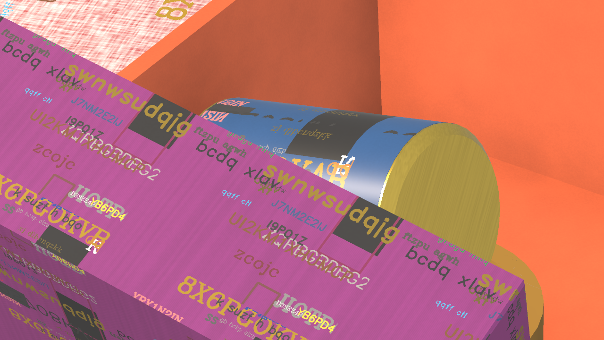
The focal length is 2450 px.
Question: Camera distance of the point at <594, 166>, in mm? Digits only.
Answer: 1043

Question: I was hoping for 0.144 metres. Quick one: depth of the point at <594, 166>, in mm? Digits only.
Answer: 1043

